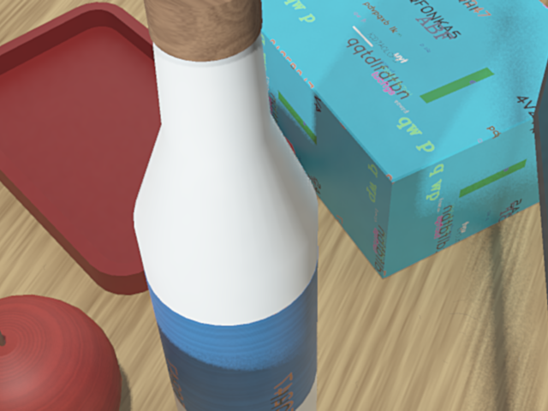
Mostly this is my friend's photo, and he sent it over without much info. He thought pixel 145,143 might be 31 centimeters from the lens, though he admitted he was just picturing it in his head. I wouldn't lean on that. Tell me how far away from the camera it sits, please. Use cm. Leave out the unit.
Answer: 51.2
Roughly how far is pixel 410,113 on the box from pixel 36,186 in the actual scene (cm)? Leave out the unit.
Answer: 20.3
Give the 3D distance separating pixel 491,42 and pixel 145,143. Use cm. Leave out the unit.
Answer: 19.2
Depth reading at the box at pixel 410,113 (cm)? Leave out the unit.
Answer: 42.2
